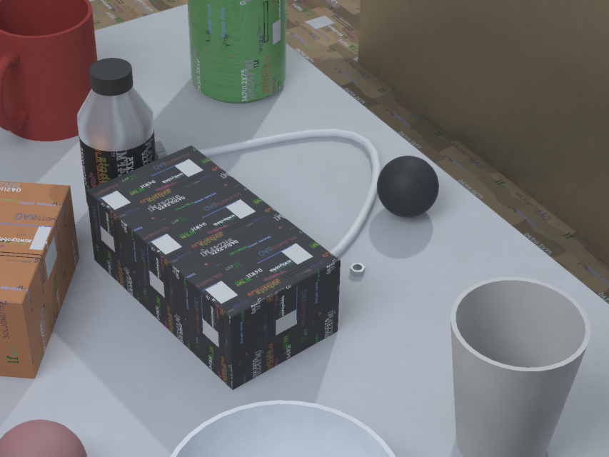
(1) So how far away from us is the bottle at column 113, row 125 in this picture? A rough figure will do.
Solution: 90 cm
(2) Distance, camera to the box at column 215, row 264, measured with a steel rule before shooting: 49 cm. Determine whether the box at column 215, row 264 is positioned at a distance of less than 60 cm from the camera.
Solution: yes
